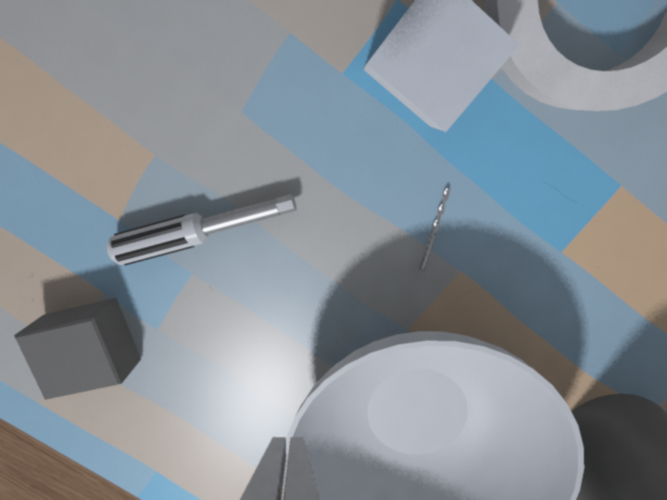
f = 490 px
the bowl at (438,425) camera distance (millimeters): 328
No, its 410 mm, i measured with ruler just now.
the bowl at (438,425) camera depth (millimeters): 410
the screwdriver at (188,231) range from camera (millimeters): 348
